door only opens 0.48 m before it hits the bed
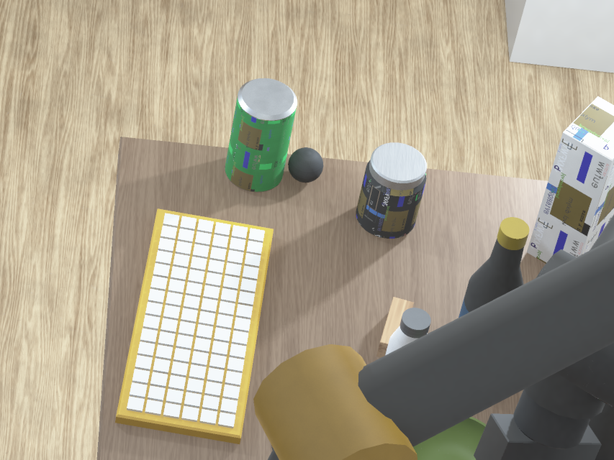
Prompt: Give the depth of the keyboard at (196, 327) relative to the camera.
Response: 2.84 m

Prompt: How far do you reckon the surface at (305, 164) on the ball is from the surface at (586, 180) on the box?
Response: 0.32 m

